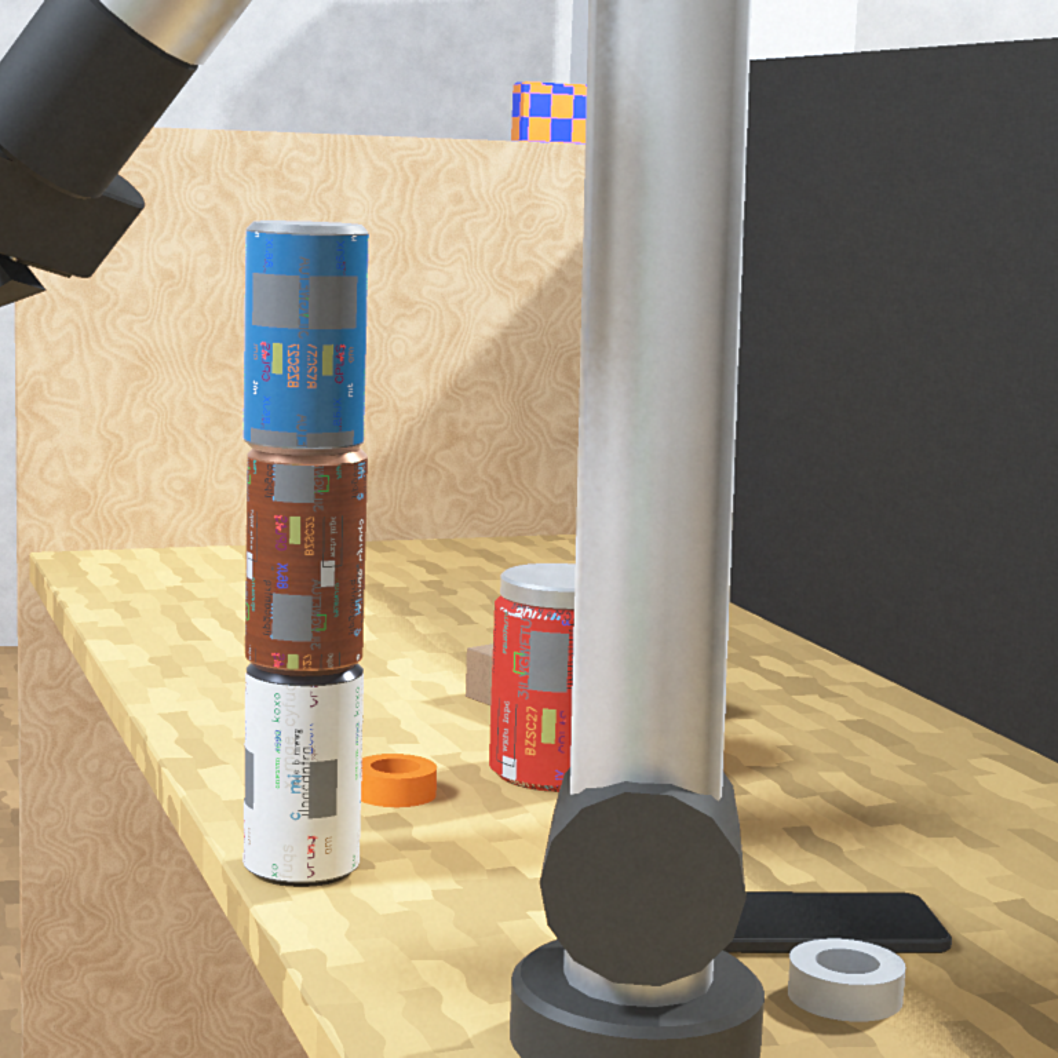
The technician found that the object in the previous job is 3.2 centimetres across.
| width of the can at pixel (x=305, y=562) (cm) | 6 |
